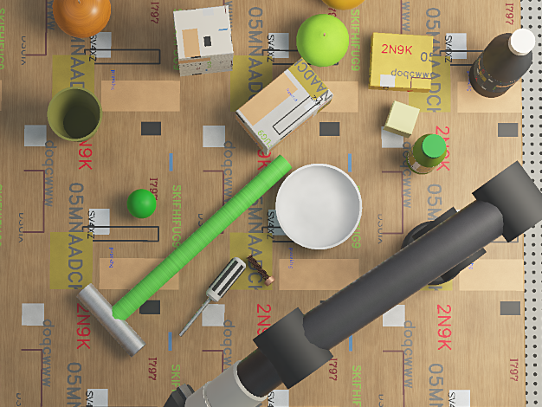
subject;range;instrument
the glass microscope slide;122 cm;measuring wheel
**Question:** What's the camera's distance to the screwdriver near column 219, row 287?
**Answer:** 214 cm.

